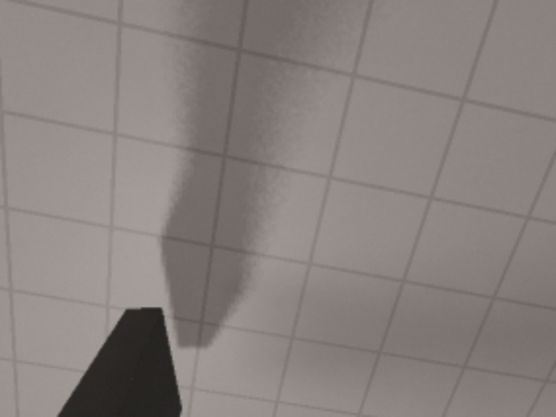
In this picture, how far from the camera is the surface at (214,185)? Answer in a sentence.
Seen from the camera, the surface at (214,185) lies at a depth of 9 cm.
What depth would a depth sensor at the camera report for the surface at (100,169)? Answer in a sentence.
The camera depth at the surface at (100,169) is 9.1 cm.
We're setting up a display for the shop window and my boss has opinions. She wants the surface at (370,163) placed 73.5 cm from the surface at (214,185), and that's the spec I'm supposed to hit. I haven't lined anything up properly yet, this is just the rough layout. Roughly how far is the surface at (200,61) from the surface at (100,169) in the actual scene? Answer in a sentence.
The surface at (200,61) and the surface at (100,169) are 2.3 cm apart.
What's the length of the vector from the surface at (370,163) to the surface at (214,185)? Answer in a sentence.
The segment joining the surface at (370,163) and the surface at (214,185) has a length of 2.4 cm.
